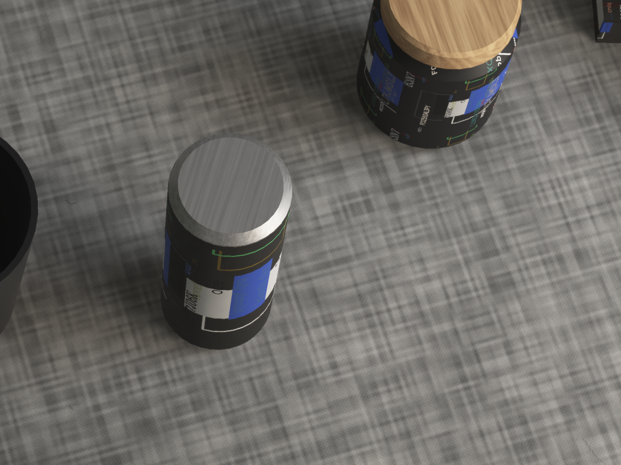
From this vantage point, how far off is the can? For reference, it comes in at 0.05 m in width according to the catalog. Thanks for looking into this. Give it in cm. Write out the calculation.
Actual size ≈ 5.0 cm (from the question)
Endpoints: (165, 230), (281, 252)
Size in the image = sqrt((281 - 165)^2 + (252 - 230)^2) = 118 px
Focal length ≈ 2270 px
Depth = focal length * actual size / size in the image = 2270 * 5.0 / 118 = 96.2 cm
